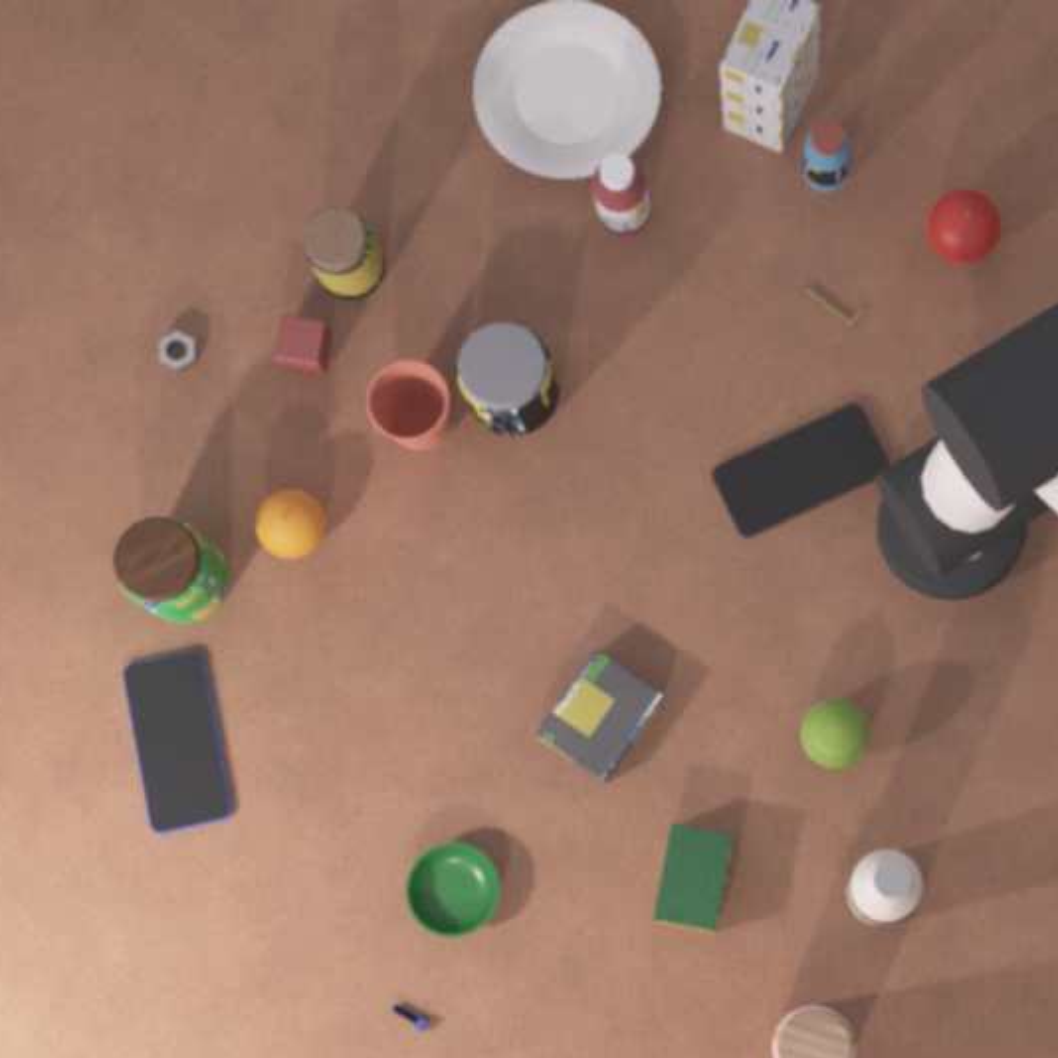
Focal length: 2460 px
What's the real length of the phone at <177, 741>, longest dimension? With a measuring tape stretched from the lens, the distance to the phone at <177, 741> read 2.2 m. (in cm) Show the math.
Depth: about 220.0 cm (your figure)
Endpoints: (161, 657), (193, 827)
Apparent size = sqrt((193 - 161)^2 + (827 - 657)^2) = 173 px
True size = depth * apparent size / focal length = 220.0 * 173 / 2460 = 15.5 cm
